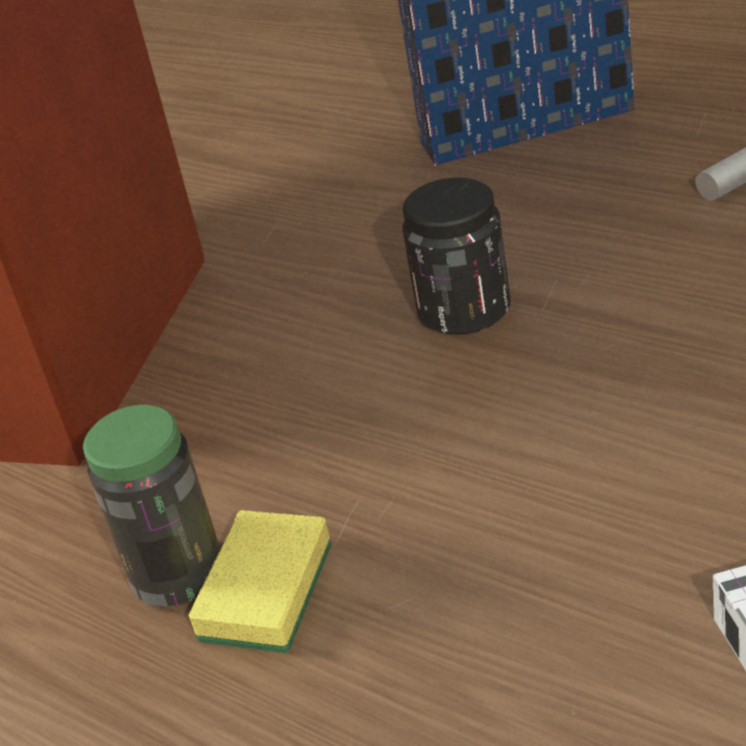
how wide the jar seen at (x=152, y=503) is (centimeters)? around 6.4 cm
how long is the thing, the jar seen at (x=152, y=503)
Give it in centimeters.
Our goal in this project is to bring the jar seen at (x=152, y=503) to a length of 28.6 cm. around 13.7 cm
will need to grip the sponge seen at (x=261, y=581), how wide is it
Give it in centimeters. around 6.9 cm
